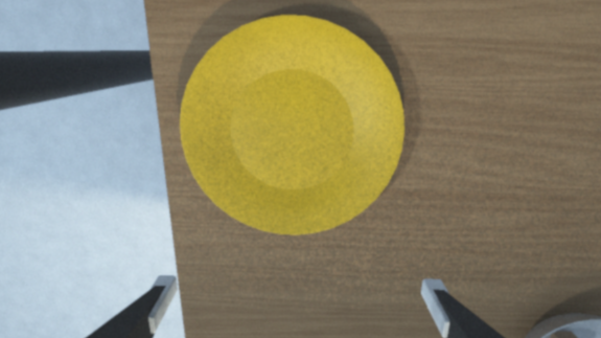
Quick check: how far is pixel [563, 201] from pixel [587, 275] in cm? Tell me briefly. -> That's roughly 12 cm.
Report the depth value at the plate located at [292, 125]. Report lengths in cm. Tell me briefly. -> It's roughly 38.3 cm from the lens.
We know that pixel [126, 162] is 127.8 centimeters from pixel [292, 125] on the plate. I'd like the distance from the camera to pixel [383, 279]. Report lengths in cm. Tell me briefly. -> Depth: 47.9 cm.
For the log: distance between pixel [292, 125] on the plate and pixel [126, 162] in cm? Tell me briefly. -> 127.8 cm, as you mentioned.
